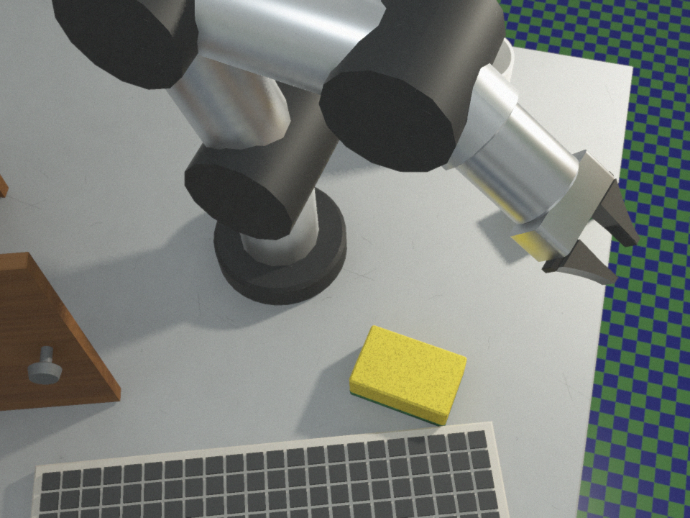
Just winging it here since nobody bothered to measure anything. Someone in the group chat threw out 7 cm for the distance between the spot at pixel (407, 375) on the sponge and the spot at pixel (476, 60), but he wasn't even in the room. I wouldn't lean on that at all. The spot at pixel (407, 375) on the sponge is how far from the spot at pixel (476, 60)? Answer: About 32.7 cm
